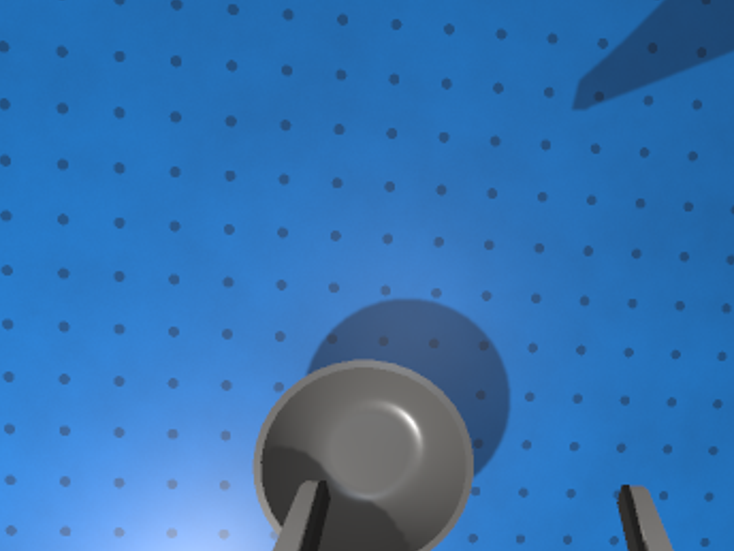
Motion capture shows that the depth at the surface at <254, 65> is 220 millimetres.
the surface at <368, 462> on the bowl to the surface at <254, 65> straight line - 149 millimetres
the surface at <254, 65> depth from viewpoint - 220 millimetres
